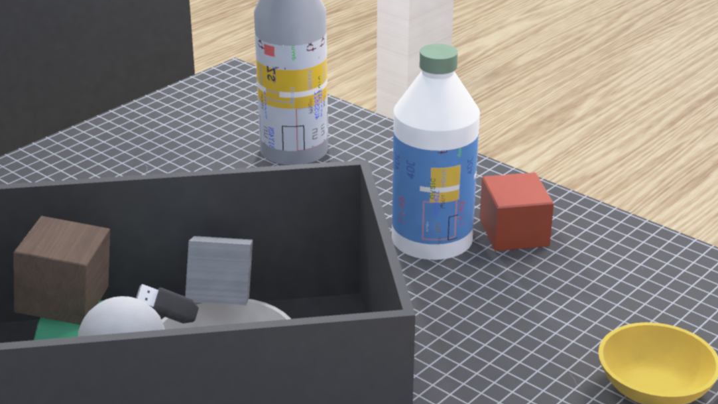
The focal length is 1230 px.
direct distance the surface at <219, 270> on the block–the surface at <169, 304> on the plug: 6 cm.
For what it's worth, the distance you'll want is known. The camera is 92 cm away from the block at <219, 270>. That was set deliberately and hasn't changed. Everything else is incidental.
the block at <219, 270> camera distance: 92 cm.
